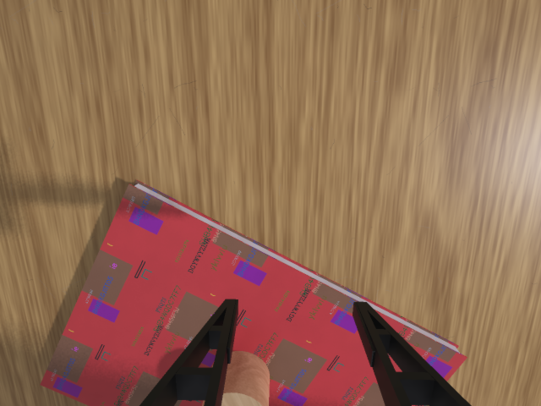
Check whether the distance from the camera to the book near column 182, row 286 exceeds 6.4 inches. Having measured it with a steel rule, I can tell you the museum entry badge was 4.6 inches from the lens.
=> Yes.
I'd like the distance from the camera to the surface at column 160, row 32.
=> 7.8 inches.
